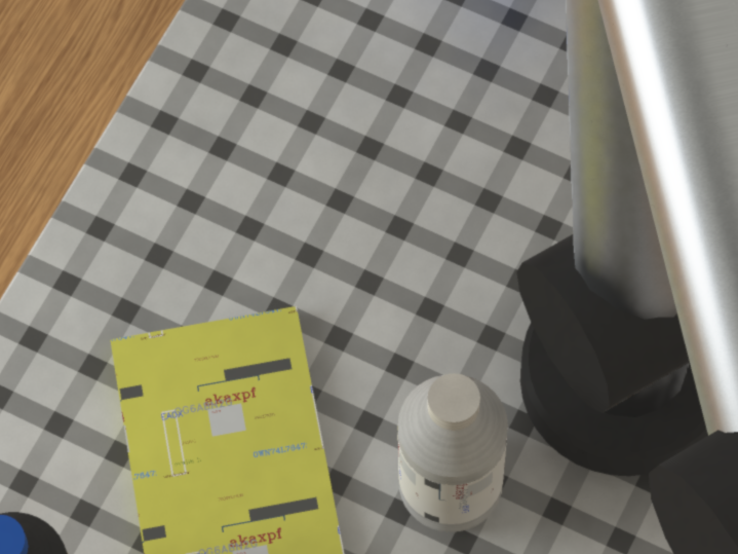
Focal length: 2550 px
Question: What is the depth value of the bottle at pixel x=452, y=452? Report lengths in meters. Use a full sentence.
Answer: The bottle at pixel x=452, y=452 is at a depth of 1.47 metres.

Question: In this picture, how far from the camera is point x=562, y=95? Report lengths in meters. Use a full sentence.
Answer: The camera depth at point x=562, y=95 is 1.69 metres.

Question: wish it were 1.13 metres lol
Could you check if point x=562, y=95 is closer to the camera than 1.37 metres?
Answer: No.

